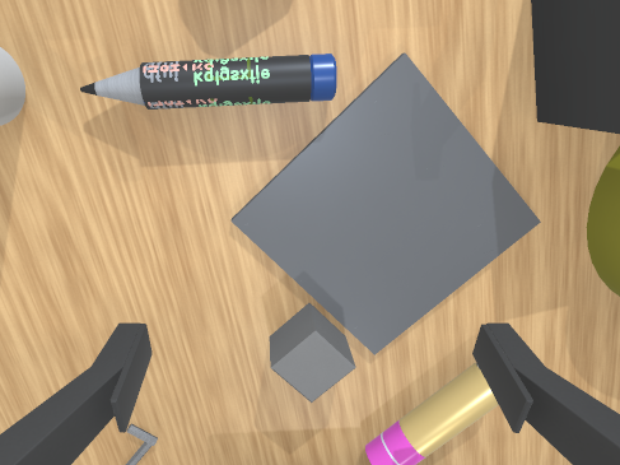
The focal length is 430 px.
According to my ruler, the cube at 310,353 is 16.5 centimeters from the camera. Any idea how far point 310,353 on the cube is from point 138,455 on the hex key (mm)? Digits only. 105
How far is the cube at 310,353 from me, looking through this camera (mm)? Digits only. 165
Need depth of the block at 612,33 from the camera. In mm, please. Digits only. 124
